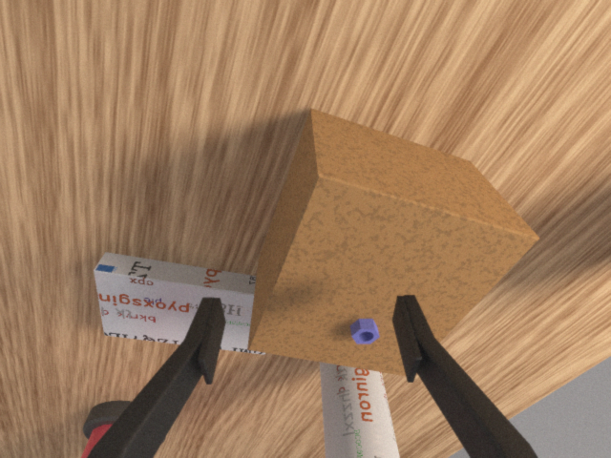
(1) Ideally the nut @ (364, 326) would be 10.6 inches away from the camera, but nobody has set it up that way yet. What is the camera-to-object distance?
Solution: 6.9 inches
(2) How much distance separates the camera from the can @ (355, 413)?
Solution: 9.8 inches
